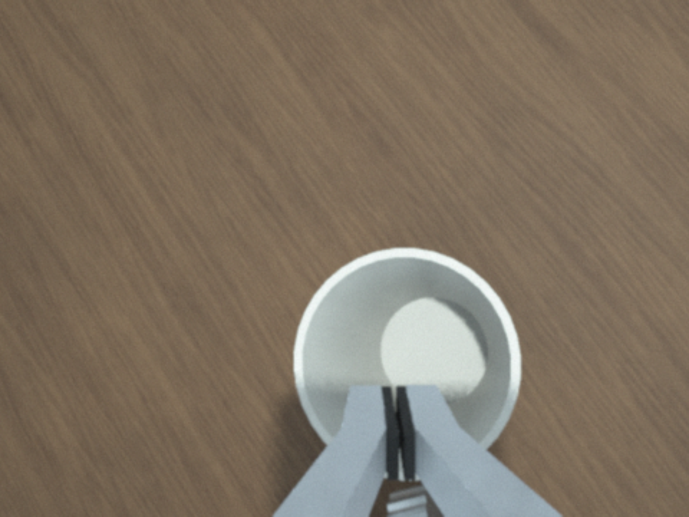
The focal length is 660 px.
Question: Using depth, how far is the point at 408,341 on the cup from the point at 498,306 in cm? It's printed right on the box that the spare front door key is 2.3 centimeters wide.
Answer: 9.3 centimeters

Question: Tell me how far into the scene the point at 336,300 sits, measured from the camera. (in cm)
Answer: 24.9 centimeters

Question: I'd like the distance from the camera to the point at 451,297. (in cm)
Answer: 29.6 centimeters

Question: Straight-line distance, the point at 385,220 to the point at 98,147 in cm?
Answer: 16.9 centimeters

